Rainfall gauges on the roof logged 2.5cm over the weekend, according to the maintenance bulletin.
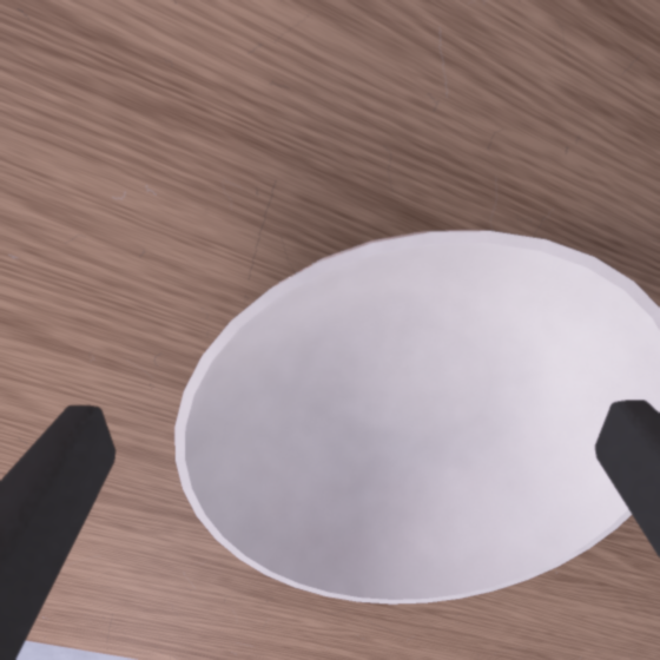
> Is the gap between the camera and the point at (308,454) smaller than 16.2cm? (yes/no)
No.
